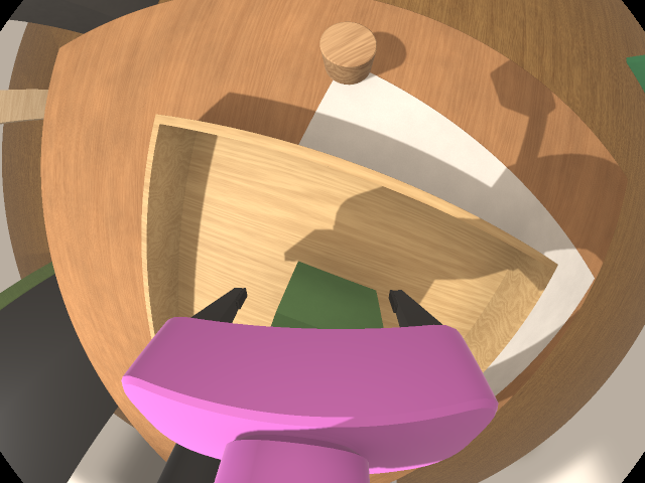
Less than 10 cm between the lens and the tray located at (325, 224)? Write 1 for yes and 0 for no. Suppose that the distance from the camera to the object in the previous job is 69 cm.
0
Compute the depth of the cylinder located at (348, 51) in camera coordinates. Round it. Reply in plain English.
The cylinder located at (348, 51) sits about 10 cm away.
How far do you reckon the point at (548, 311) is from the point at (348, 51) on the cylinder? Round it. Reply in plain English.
It's about 30 cm.
